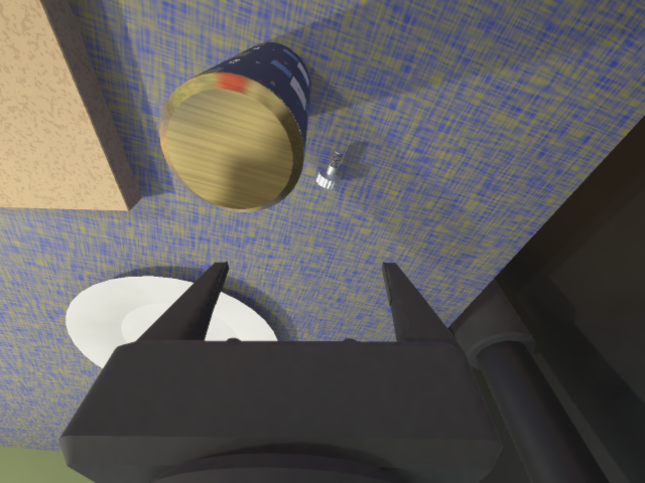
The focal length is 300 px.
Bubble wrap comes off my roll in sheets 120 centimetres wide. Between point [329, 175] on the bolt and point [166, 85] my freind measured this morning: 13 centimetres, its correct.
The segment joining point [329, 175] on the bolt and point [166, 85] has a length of 13 centimetres.
